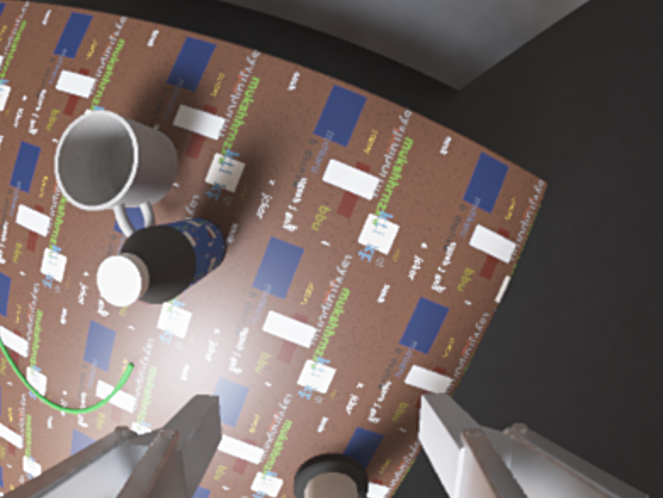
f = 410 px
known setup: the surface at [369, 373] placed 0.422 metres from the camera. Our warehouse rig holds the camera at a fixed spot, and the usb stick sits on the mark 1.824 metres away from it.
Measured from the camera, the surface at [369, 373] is 0.422 metres away.
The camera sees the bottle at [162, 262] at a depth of 0.251 metres.
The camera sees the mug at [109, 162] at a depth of 0.381 metres.
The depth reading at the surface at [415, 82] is 1.008 metres.
